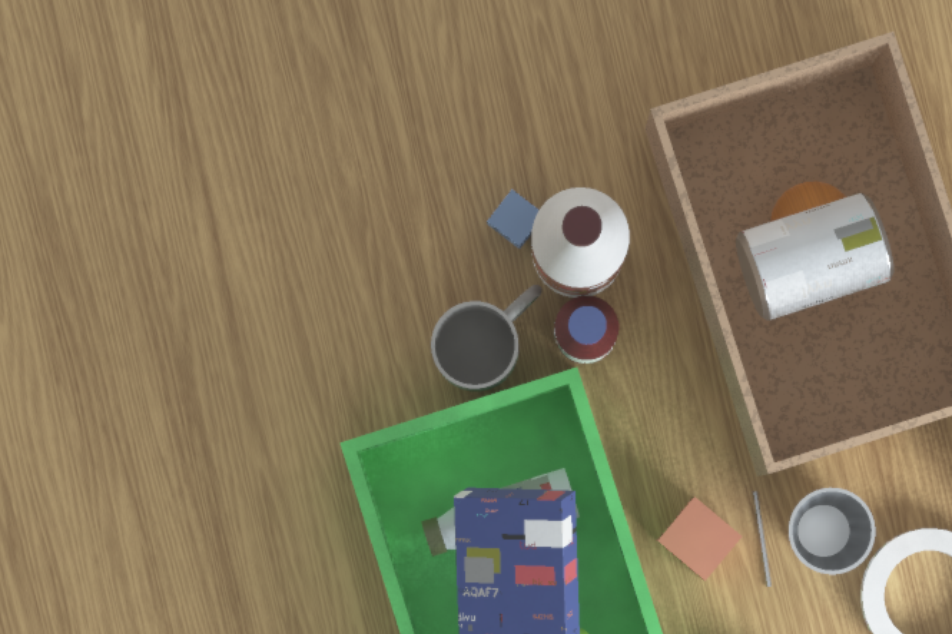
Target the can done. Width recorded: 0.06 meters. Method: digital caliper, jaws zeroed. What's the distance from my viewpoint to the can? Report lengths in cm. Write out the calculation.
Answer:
Real span ~ 6.0 cm (from the question)
Endpoints: (800, 212), (829, 299)
Apparent span = sqrt((829 - 800)**2 + (299 - 212)**2) = 92 px
Focal length ~ 4170 px
Depth = focal length * real span / apparent span = 4170 * 6.0 / 92 = 272.0 cm
